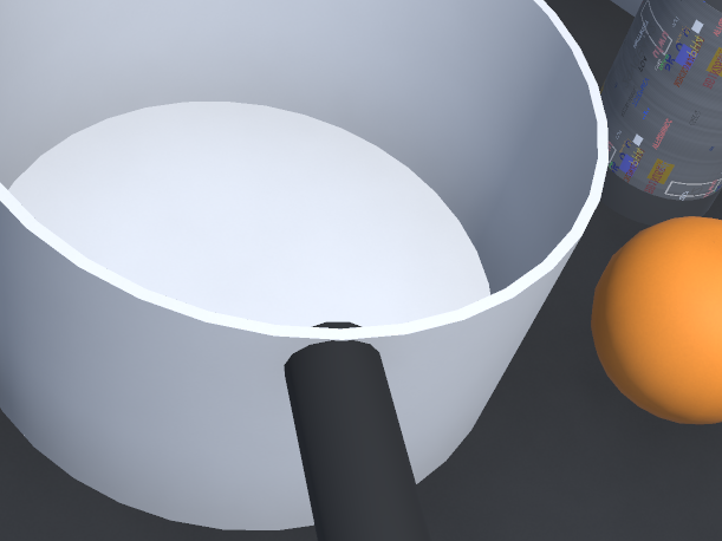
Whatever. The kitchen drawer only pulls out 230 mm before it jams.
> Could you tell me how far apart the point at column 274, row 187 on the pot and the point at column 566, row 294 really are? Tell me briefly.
Close to 104 mm.
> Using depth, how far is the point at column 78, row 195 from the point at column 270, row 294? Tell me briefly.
Estimated: 68 mm.
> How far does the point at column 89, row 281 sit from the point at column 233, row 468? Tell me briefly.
Estimated: 69 mm.
